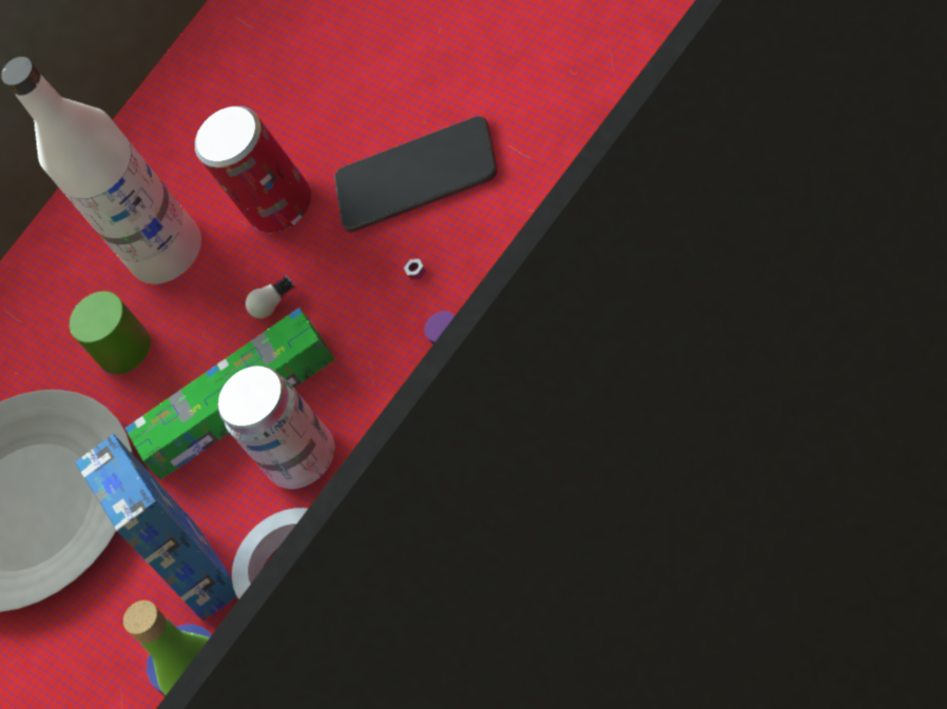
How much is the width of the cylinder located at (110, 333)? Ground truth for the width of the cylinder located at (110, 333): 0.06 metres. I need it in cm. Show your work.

Physical size ≈ 6.0 cm (given)
No estimate is needed, so the answer is 6.0 cm.
